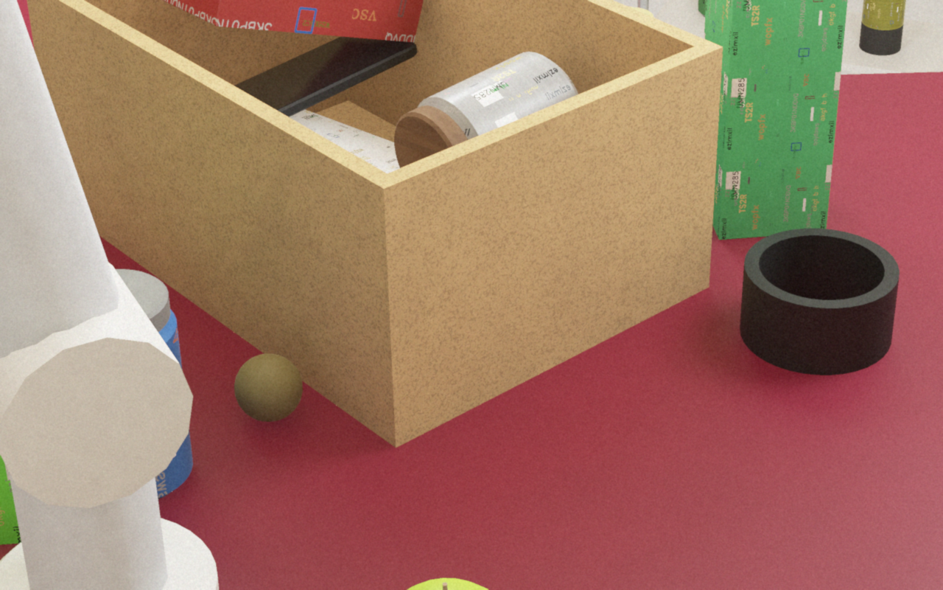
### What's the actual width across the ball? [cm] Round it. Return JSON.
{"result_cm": 4}

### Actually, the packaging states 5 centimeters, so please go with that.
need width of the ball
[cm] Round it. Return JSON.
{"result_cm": 5}

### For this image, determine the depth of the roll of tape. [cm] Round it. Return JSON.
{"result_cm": 147}

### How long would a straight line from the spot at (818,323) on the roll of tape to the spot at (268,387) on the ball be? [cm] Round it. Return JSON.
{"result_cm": 42}

